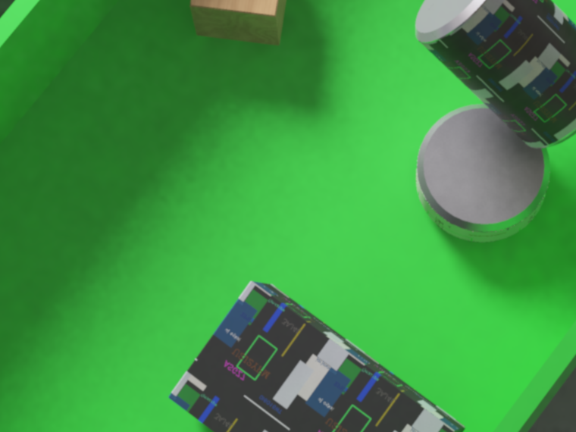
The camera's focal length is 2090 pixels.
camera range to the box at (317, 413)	1.25 m
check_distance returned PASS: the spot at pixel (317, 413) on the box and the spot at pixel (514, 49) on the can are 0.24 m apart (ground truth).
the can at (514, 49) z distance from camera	1.21 m
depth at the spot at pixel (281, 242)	1.31 m
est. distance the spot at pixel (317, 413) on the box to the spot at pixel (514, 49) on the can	0.24 m
